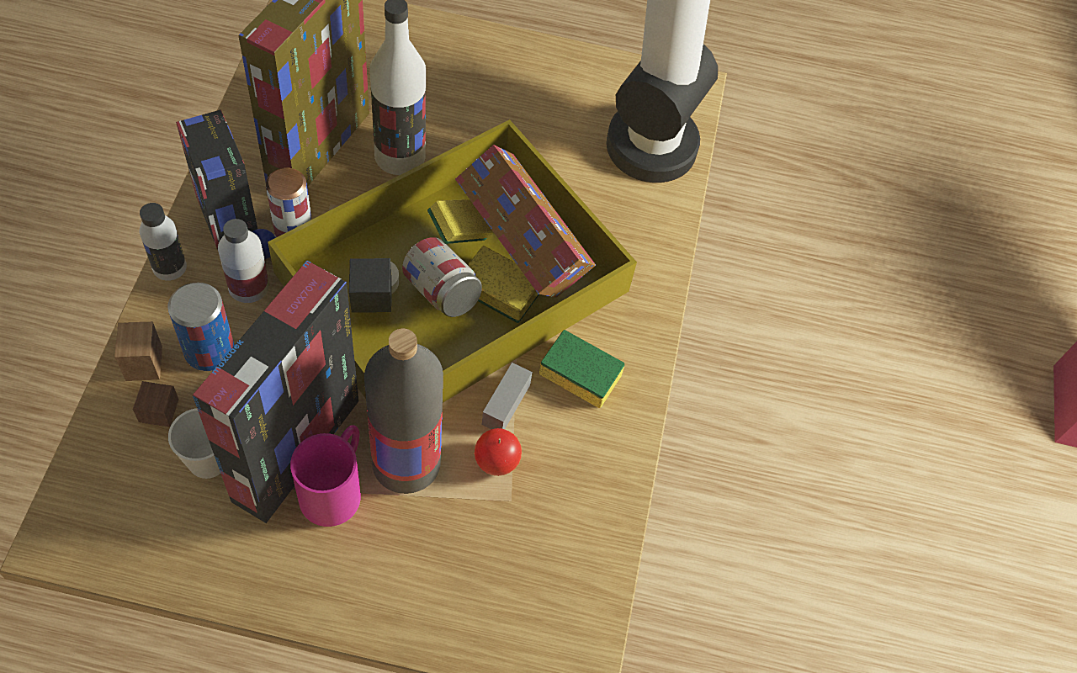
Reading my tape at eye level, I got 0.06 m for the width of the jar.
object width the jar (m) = 0.06
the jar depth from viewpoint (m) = 1.37
